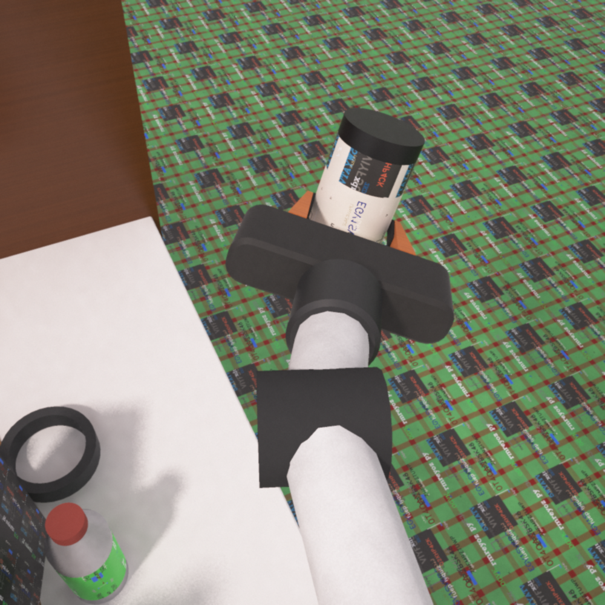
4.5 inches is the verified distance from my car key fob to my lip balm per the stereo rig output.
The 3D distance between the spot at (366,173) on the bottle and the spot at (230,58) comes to 96.9 inches.
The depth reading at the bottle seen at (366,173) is 19.1 inches.
